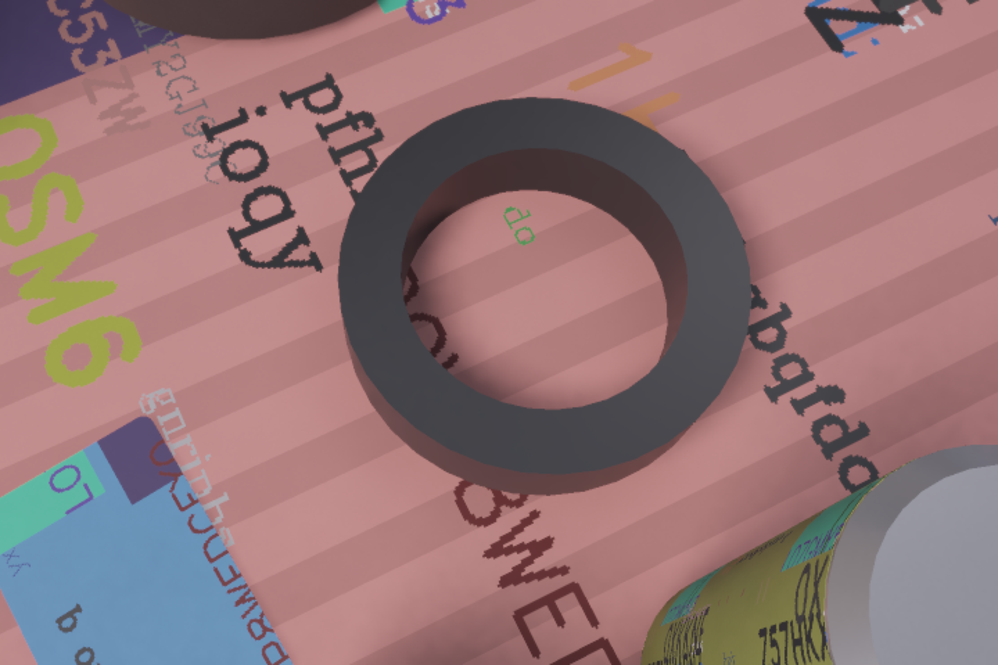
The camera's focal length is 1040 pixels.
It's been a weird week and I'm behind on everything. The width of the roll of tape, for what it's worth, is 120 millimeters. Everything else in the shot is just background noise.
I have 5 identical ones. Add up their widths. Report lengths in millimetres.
600 millimeters
